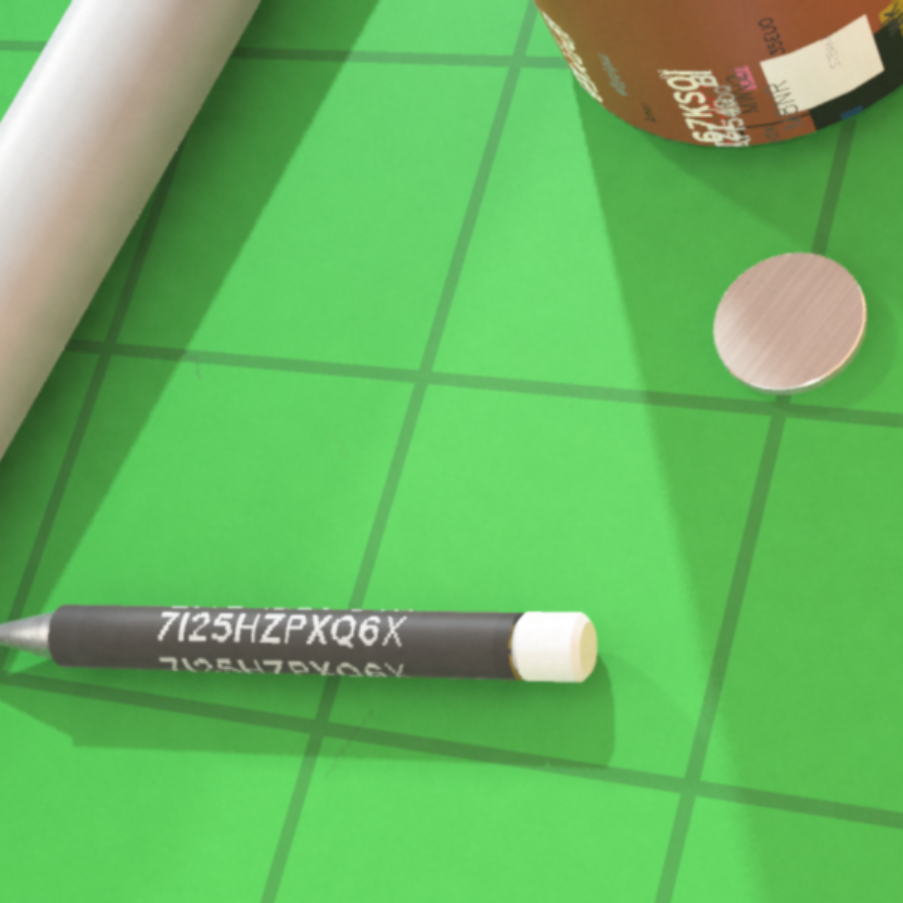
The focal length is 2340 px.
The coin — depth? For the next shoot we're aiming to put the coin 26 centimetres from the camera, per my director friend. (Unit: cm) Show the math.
Actual span: about 2.1 cm
Edges: (714, 324), (866, 324)
Span in the image = 866 - 714 = 152 px
Distance from the camera = focal length * actual span / span in the image = 2340 * 2.1 / 152 = 32.3 cm
